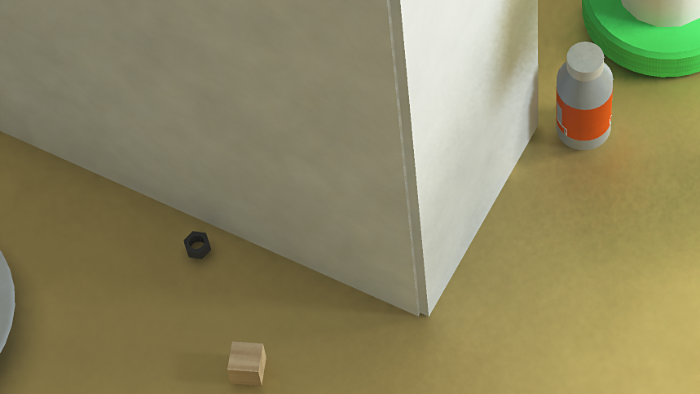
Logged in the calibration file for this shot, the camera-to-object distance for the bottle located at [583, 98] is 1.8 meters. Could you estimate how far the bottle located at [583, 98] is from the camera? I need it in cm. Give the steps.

Distance from the camera ≈ 180.0 cm (as stated)
No estimate is needed, so the answer is 180.0 cm.
